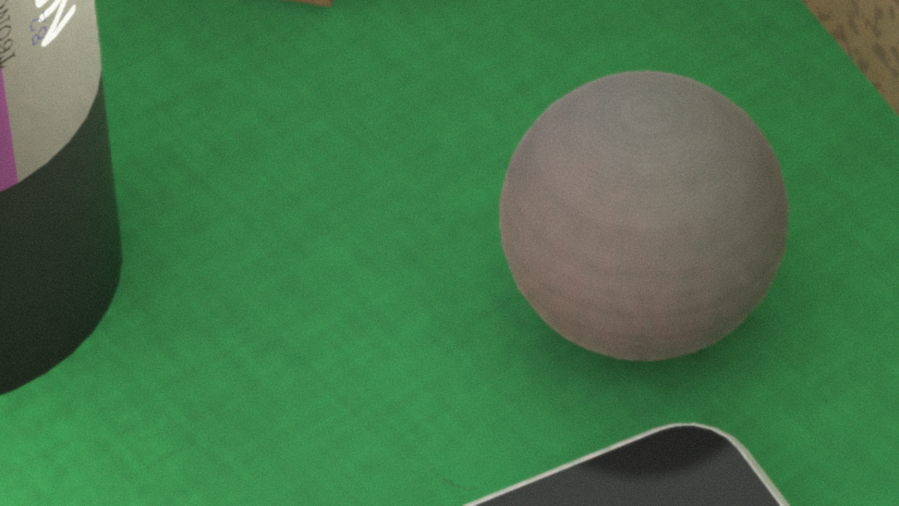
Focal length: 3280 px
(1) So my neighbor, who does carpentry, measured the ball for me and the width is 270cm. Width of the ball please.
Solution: It looks closer to 4.2cm, so I'd double-check that 270cm.
